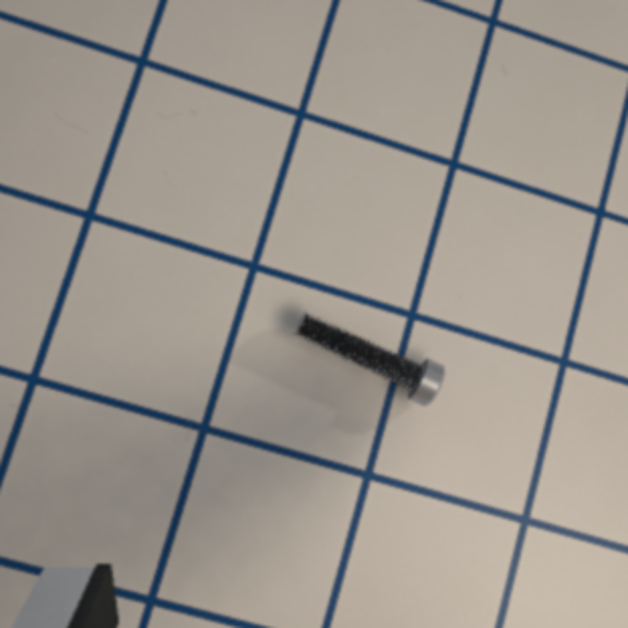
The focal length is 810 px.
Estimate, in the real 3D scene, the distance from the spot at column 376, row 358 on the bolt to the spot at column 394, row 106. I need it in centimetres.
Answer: 7
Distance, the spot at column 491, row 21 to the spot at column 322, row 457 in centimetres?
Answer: 14
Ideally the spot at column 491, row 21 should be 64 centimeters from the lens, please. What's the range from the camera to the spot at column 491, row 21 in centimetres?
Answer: 24
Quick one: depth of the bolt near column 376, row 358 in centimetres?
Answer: 21
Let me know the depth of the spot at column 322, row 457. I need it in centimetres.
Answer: 22
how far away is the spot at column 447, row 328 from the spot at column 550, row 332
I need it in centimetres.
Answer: 3
